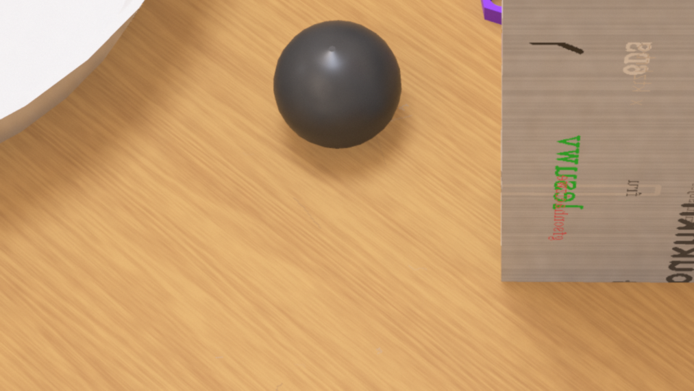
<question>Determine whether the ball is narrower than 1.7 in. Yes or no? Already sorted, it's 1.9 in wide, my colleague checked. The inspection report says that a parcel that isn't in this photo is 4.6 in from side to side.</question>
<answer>No.</answer>
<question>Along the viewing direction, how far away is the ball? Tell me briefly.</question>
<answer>Depth: 23.8 in.</answer>
